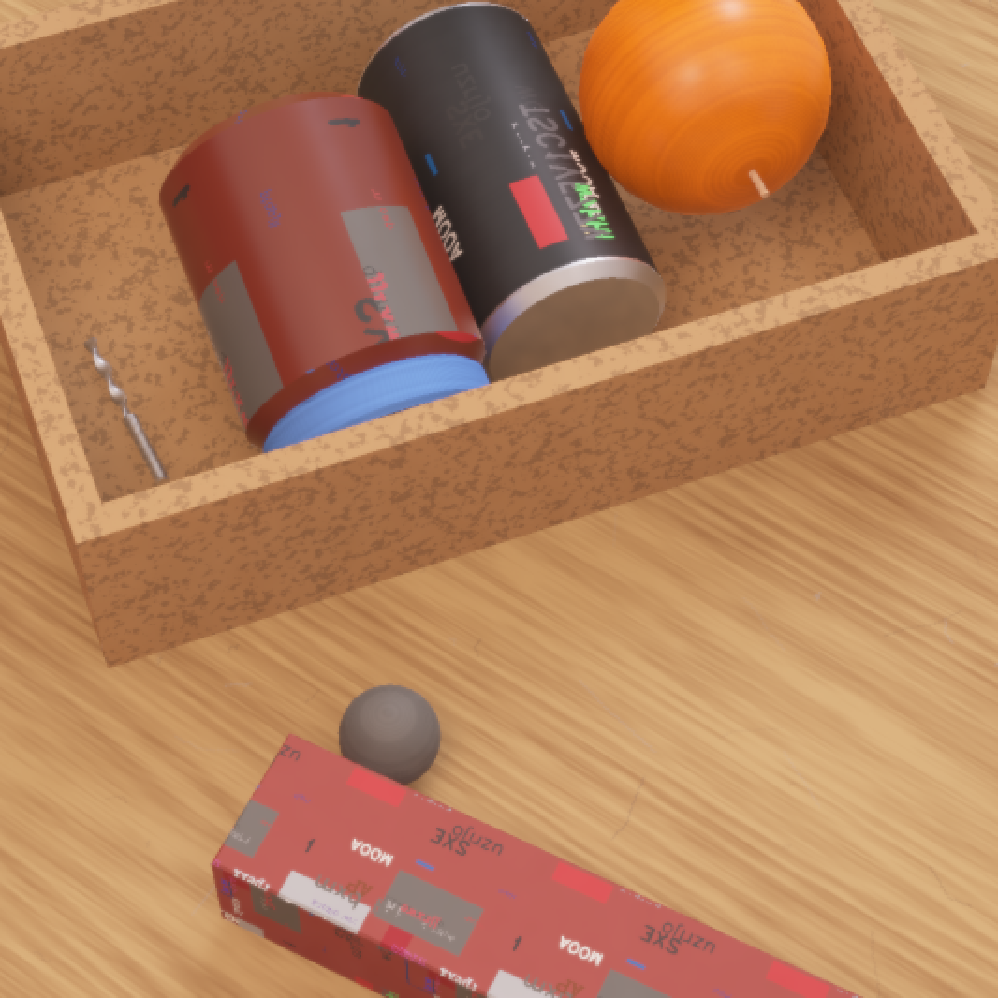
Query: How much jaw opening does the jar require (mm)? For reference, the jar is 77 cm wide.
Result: I think there's been a mix-up: it looks like 77 mm, not 77 cm.
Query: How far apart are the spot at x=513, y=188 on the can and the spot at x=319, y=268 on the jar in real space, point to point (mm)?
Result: 80 mm
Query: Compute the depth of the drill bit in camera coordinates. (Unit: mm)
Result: 838 mm
